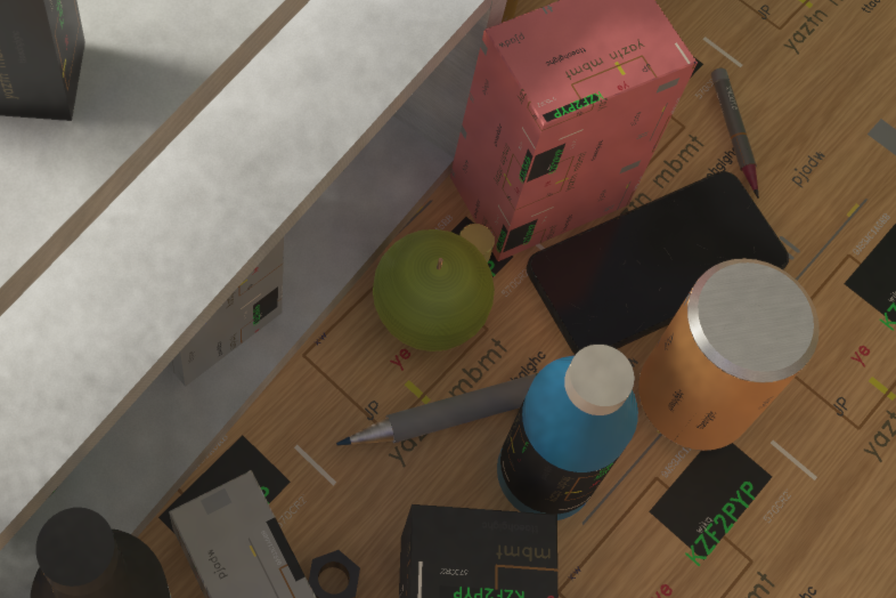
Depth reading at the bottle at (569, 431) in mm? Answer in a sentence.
The distance from the camera to the bottle at (569, 431) is 711 mm.

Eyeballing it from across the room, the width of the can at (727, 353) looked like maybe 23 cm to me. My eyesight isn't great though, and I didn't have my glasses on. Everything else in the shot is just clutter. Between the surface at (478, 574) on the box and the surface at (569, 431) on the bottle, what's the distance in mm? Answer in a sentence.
A string stretched from the surface at (478, 574) on the box to the surface at (569, 431) on the bottle would measure 88 mm.

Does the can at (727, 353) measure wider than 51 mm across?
Yes

